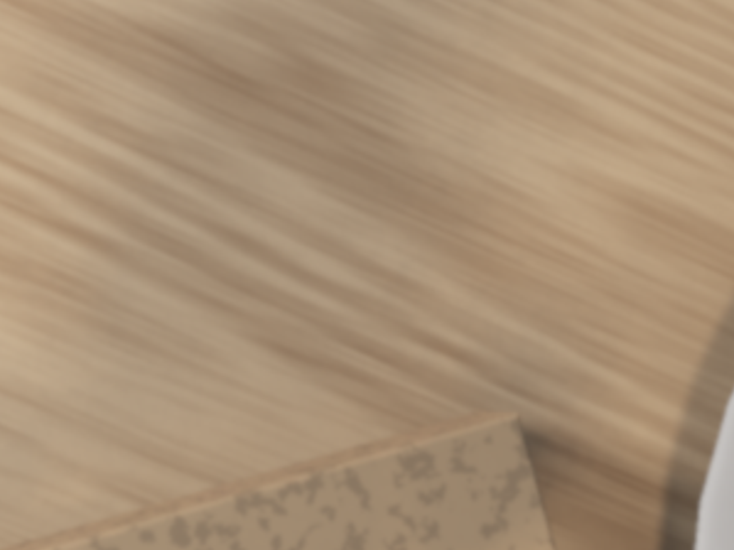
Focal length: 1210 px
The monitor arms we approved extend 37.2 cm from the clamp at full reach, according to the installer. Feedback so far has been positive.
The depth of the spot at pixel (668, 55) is 28.8 cm.
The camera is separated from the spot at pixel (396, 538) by 23.5 cm.
